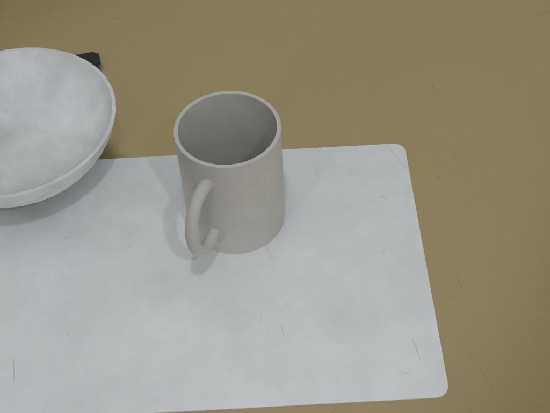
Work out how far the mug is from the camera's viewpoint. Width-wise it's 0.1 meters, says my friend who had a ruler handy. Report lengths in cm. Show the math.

Real span = 10.0 cm (from the question)
Endpoints: (181, 176), (282, 168)
Span in the image = √((282 - 181)² + (176 - 168)²) = 101 px
Focal length ≈ 910 px
Depth = focal length × real span / span in the image = 910 × 10.0 / 101 = 90.1 cm
